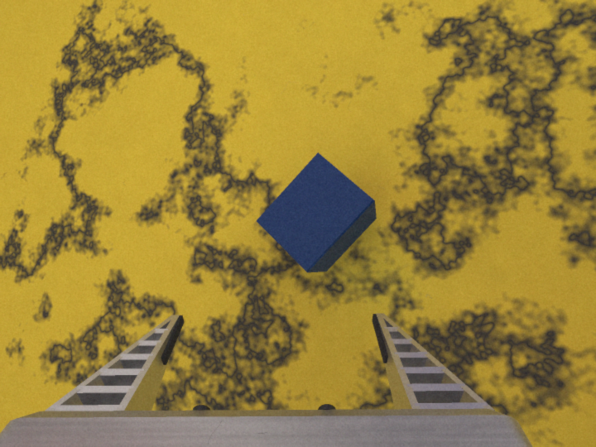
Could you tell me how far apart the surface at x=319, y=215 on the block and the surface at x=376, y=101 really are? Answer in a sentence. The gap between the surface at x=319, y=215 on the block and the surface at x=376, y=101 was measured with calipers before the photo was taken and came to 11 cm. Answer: From the surface at x=319, y=215 on the block to the surface at x=376, y=101 it is 11 cm.
